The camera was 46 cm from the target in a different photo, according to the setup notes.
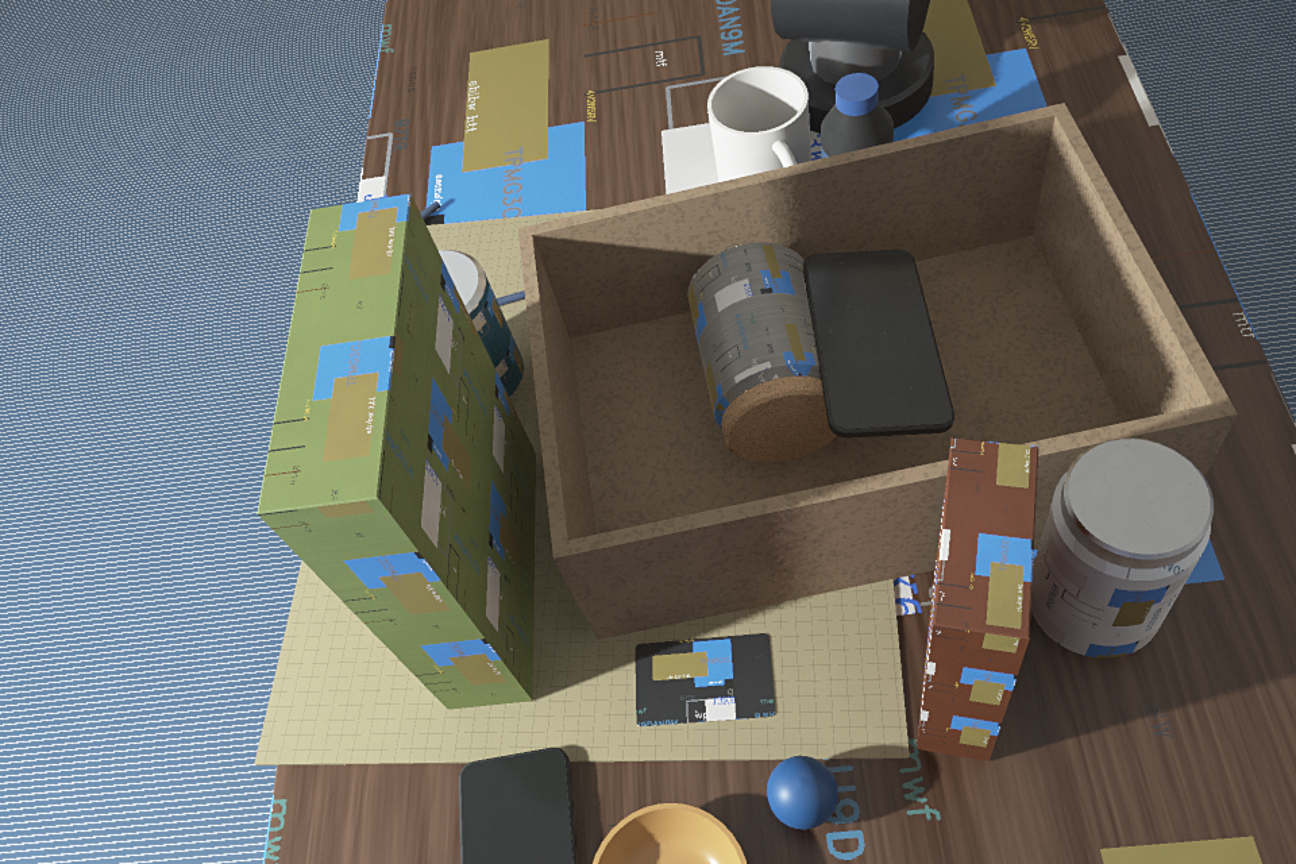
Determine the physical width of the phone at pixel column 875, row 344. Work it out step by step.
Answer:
Depth: about 69.6 cm
Edge pixels: (817, 353), (933, 334)
Span in the image = sqrt((933 - 817)^2 + (353 - 334)^2) = 118 px
Focal length: about 1080 px
Real span = depth * span in the image / focal length = 69.6 * 118 / 1080 = 7.6 cm
